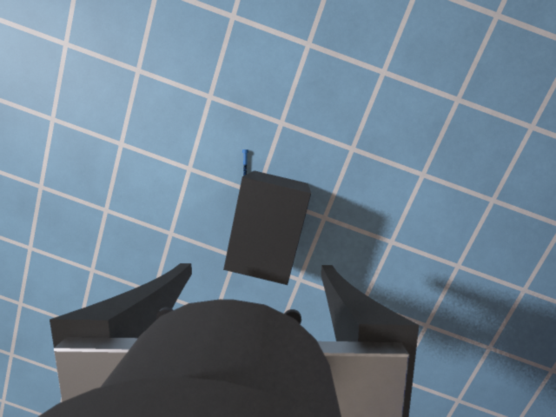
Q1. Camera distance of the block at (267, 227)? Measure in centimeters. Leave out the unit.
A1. 18.5

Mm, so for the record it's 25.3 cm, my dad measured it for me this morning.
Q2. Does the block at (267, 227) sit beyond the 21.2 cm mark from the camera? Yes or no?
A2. yes

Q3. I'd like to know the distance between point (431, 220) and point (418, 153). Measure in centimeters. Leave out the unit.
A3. 7.5

